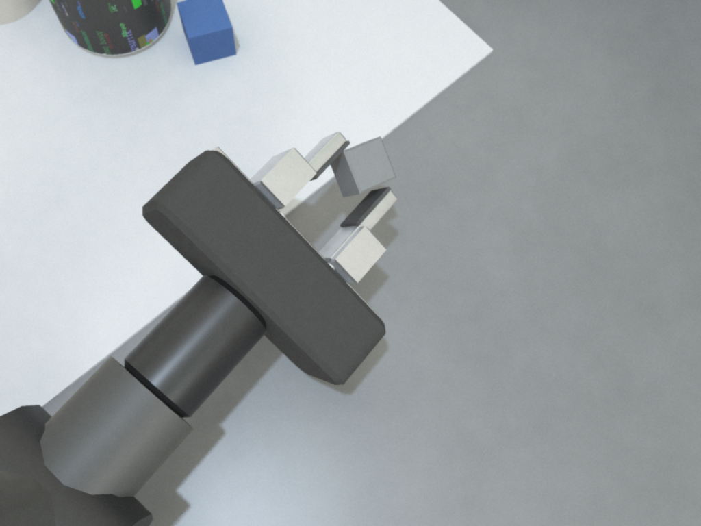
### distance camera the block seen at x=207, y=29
about 44.8cm

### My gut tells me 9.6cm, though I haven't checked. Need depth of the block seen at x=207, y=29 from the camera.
about 44.8cm

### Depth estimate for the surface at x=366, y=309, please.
about 33.7cm

